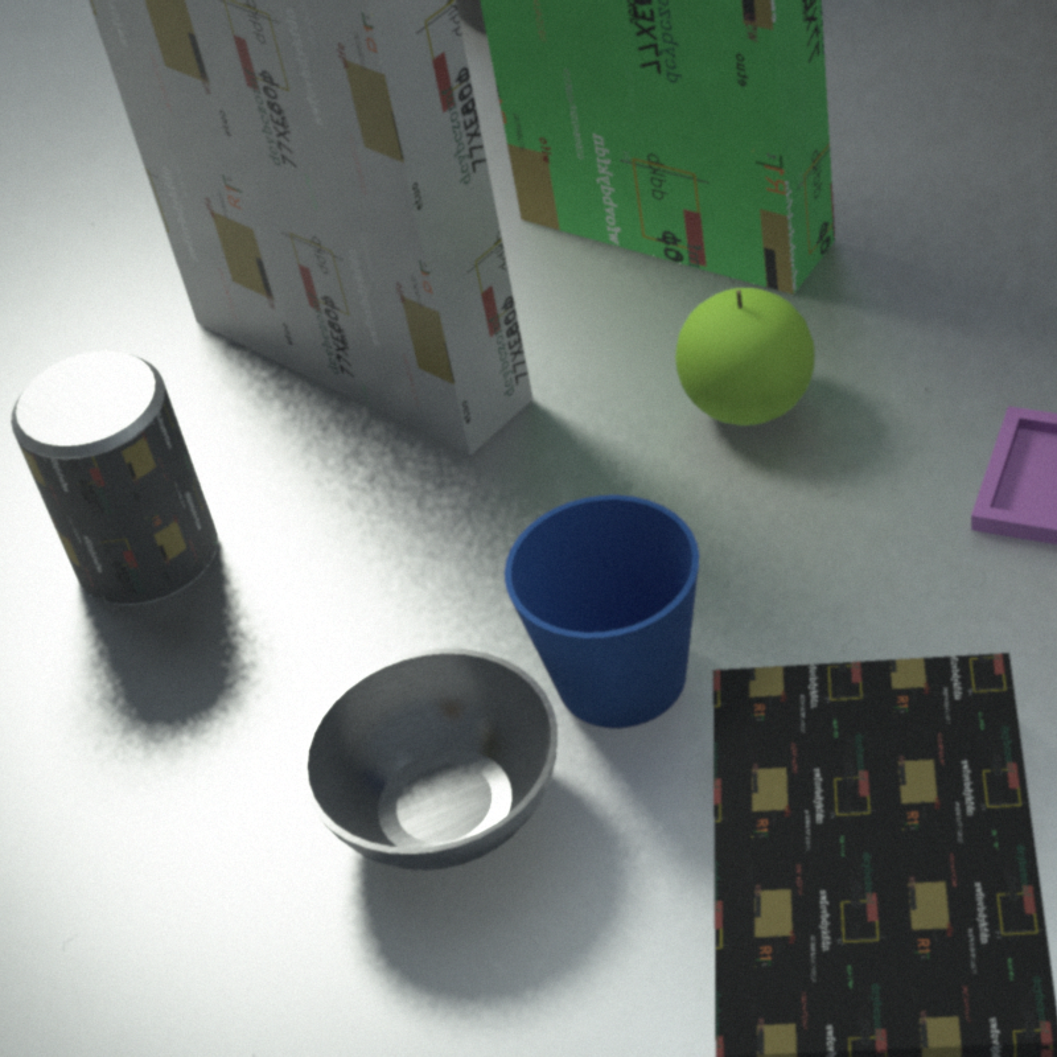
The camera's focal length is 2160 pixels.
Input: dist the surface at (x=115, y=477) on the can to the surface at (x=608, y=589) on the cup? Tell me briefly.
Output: ~23.8cm
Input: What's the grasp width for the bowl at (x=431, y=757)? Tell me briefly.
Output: I'd say 11.1cm.
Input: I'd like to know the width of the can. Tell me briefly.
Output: Approximately 7.2cm.
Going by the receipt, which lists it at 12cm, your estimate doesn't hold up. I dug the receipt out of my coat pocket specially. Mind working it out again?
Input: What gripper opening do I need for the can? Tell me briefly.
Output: 12cm wide.
